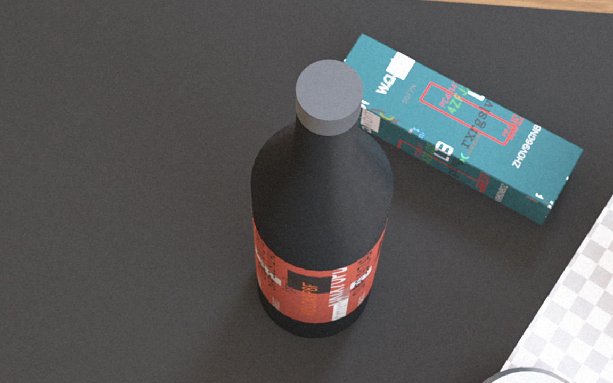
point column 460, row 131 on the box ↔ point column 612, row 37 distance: 15 cm
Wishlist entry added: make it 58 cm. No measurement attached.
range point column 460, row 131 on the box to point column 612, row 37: 15 cm
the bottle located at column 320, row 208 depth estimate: 63 cm
